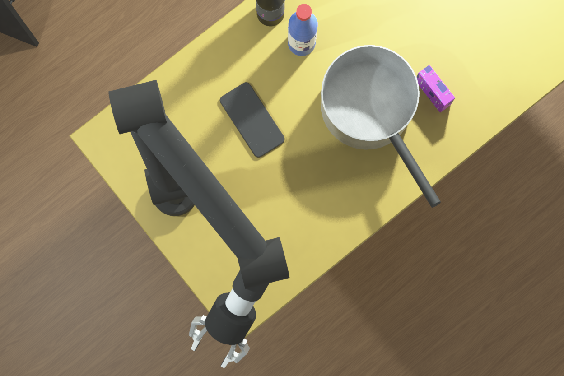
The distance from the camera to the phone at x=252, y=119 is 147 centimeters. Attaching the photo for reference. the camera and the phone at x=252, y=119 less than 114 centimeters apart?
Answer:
No
